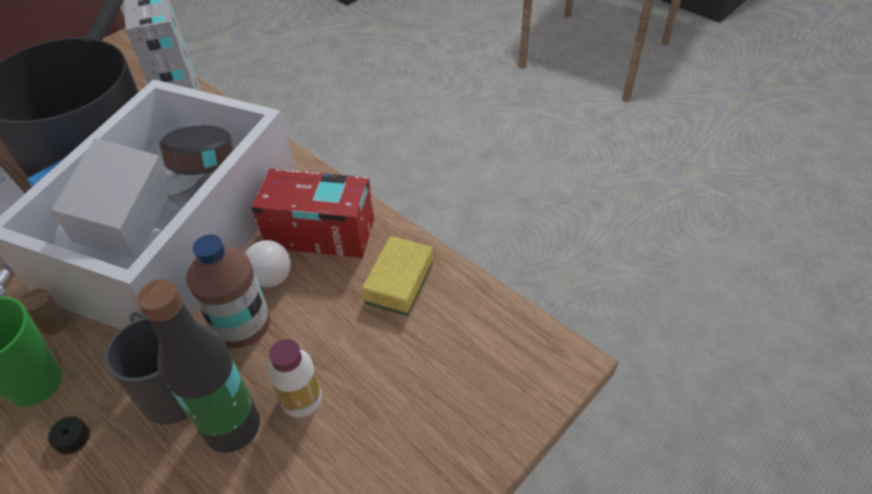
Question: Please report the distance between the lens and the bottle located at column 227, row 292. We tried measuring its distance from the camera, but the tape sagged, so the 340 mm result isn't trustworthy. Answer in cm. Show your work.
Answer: Actual span: about 6.5 cm
Edges: (198, 304), (255, 275)
Span in the image = sqrt((255 - 198)^2 + (304 - 275)^2) = 64 px
Focal length: about 660 px
Distance = focal length * actual span / span in the image = 660 * 6.5 / 64 = 67.0 cm
